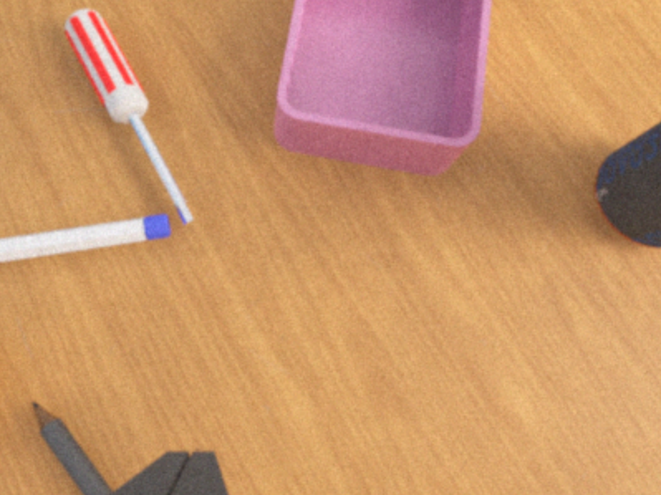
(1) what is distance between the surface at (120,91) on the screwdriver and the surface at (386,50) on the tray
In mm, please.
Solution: 136
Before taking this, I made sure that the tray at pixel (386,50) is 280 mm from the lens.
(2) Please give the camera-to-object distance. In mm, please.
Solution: 280
